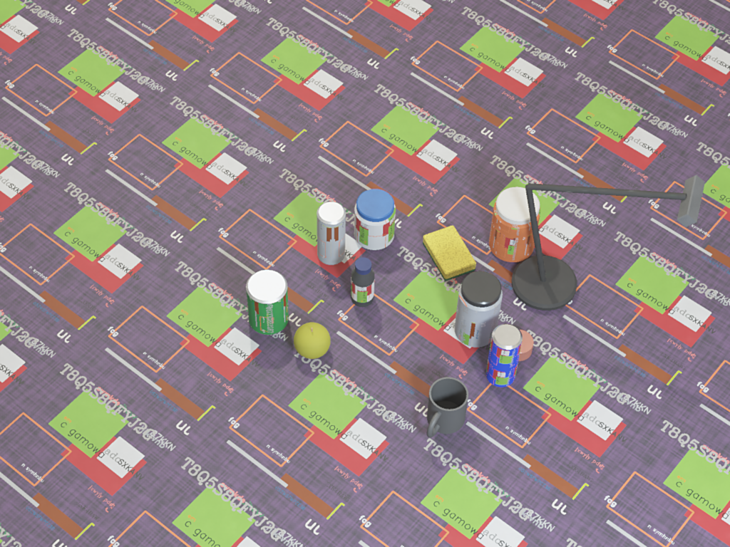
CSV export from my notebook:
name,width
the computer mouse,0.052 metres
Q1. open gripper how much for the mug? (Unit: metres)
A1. about 0.07 metres

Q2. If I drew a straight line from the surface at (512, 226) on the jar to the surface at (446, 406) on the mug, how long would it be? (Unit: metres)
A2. about 0.36 metres

